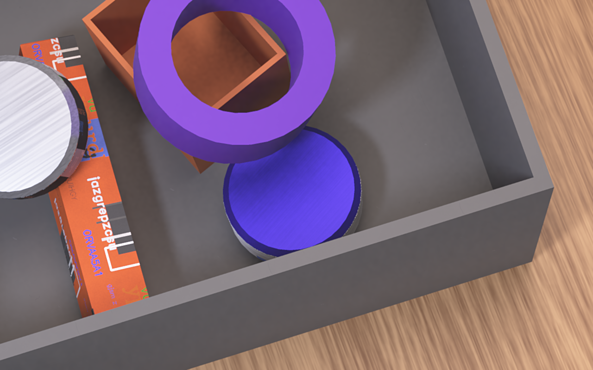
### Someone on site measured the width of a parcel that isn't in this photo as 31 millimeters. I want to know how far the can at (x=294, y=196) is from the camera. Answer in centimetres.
99.9 centimetres

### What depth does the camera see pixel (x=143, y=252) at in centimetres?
103.2 centimetres

